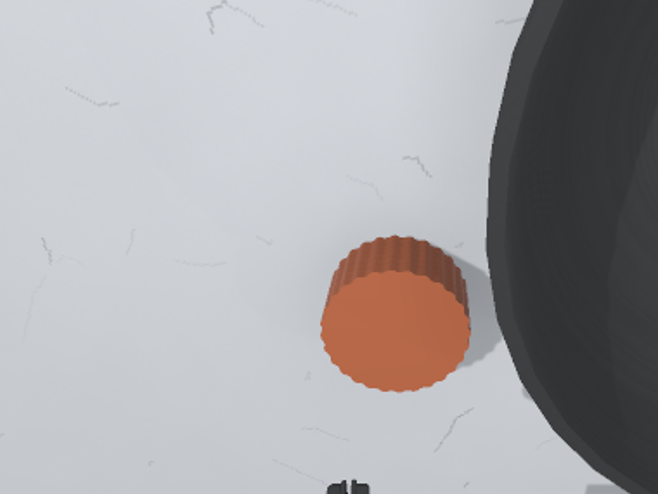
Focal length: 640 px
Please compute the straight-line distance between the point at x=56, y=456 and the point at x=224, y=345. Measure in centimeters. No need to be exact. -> 8 cm
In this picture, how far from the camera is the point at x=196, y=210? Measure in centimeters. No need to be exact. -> 18 cm
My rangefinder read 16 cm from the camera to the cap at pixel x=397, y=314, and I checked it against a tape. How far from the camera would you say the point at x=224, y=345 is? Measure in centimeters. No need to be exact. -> 20 cm
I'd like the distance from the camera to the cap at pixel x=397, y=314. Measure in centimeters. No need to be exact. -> 16 cm
